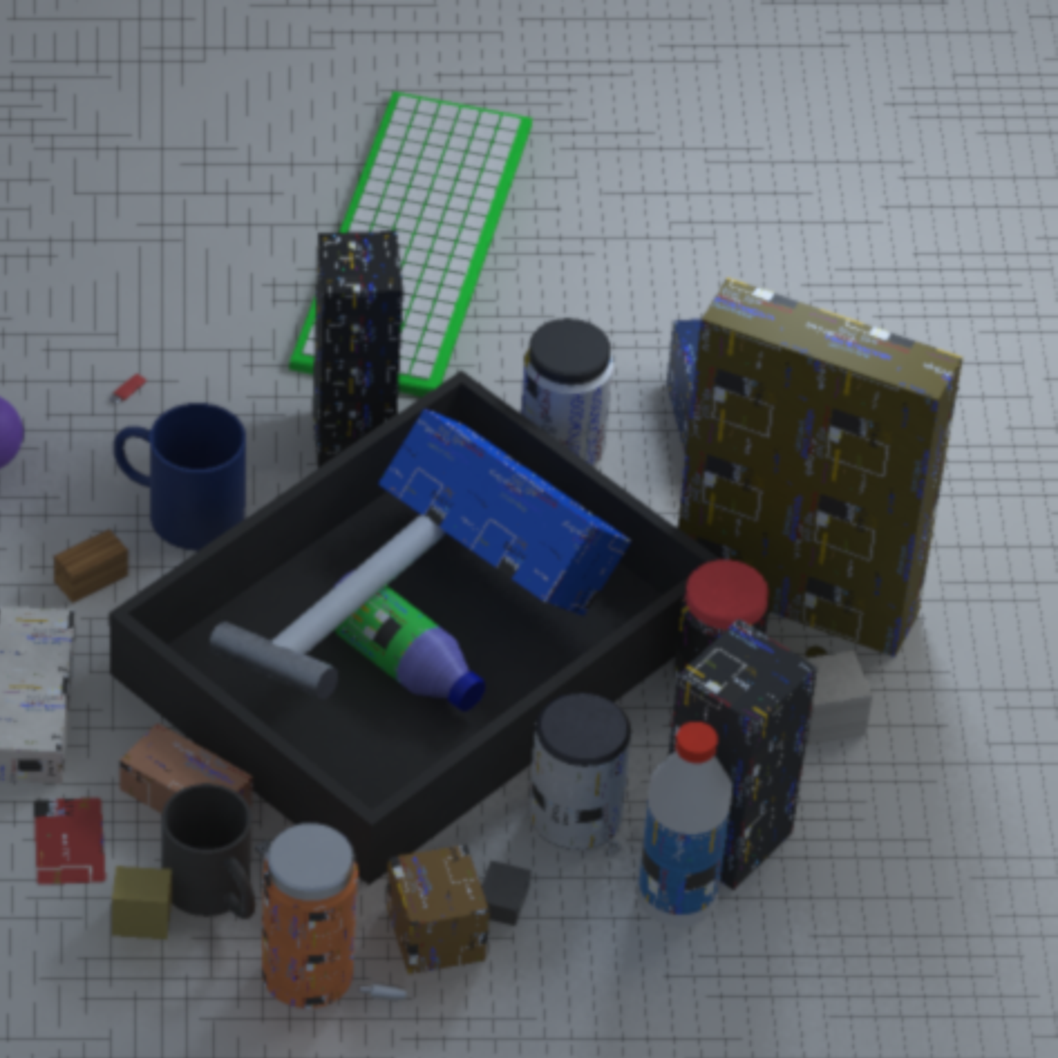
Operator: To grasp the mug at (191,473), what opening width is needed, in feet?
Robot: Around 0.3 ft
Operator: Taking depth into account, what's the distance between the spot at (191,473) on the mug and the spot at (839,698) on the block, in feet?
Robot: Around 1.8 ft
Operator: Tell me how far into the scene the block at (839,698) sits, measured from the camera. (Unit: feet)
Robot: Around 12.6 ft
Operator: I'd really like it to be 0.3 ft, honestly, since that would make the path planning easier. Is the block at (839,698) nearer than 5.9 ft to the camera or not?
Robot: No
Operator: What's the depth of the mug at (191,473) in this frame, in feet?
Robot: Around 12.9 ft
